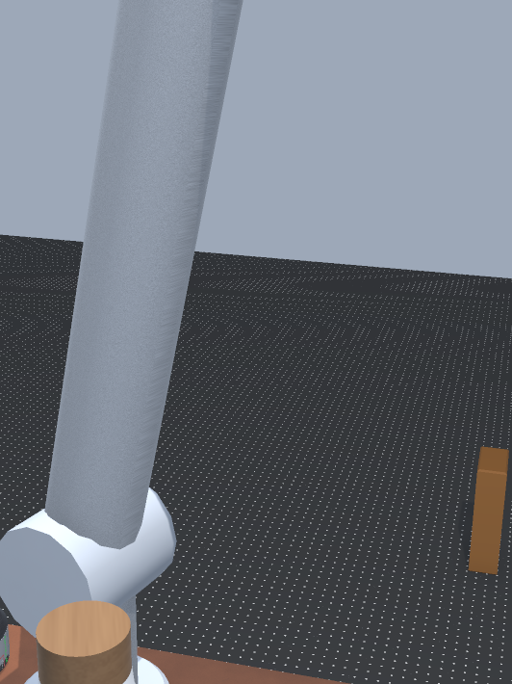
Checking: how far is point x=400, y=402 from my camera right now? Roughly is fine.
About 136 inches.

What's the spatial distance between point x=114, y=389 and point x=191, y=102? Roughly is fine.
Approximately 7 inches.

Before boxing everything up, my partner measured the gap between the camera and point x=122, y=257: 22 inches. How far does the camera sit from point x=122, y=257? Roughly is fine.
The stated value is 22 inches.

